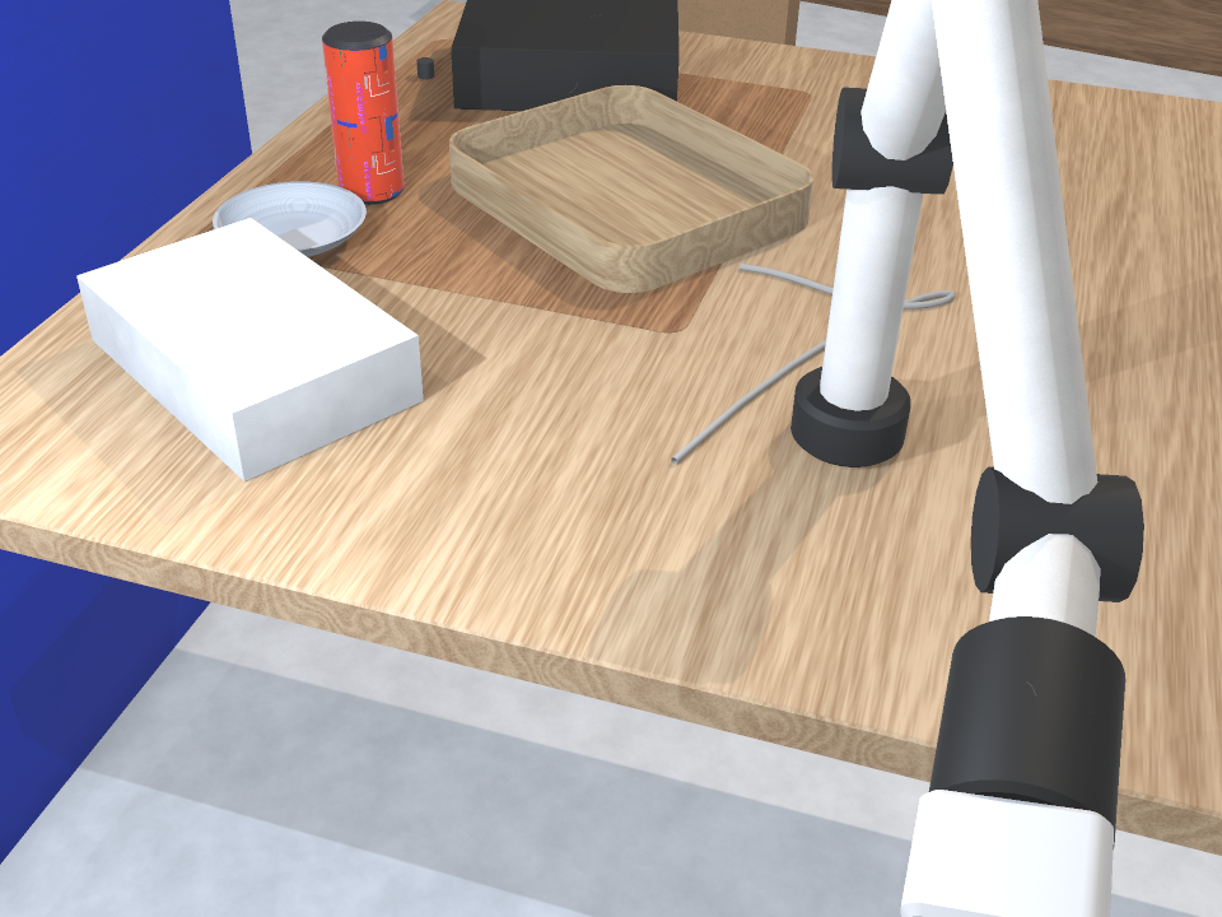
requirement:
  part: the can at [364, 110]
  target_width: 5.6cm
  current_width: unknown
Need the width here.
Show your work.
Distance from the camera ≈ 105.7 cm
Endpoints: (330, 115), (398, 110)
Span in pixels = √((398 - 330)² + (115 - 110)²) = 68 px
Focal length ≈ 1360 px
Real span = distance from the camera · span in pixels / focal length = 105.7 · 68 / 1360 = 5.3 cm
